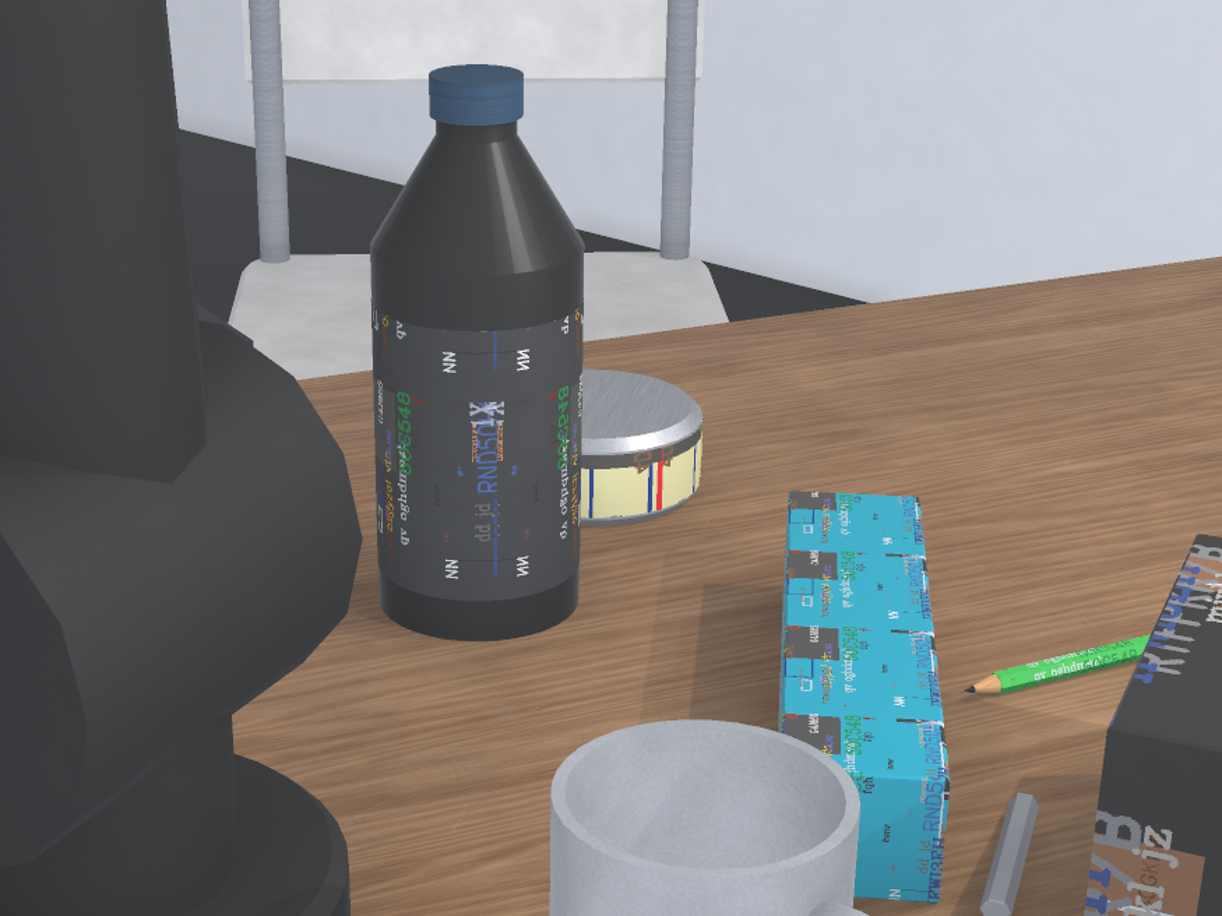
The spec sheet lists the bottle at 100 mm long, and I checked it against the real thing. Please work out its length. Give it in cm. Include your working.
True span ≈ 10.0 cm (your figure)
There's nothing to calculate: the length is 10.0 cm.
